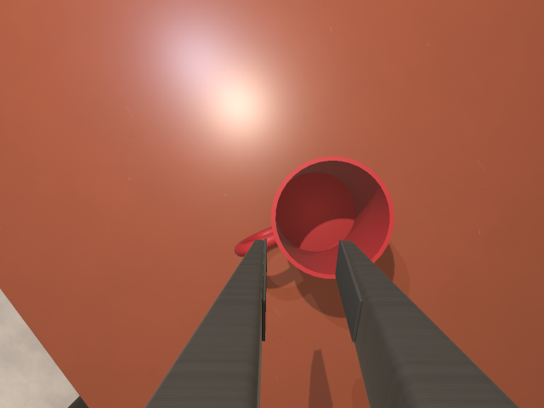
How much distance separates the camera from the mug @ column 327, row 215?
332 millimetres

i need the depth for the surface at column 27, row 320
341 millimetres

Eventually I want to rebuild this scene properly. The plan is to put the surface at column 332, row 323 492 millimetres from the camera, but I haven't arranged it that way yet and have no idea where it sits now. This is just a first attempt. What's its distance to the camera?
338 millimetres

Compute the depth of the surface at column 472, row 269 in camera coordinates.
335 millimetres

